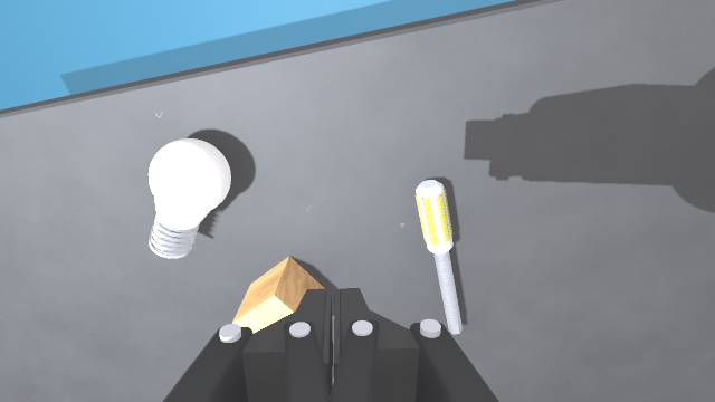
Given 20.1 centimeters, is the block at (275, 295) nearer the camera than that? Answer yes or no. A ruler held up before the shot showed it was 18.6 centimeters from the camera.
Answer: Yes.
